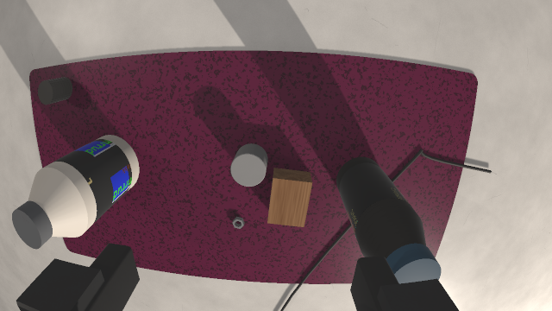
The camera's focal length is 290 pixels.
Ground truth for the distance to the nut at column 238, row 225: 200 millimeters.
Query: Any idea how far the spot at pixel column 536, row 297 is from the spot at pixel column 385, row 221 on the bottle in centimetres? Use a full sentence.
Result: The 3D distance between the spot at pixel column 385, row 221 on the bottle and the spot at pixel column 536, row 297 comes to 37.1 cm.
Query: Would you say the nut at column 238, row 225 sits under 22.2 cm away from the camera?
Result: yes
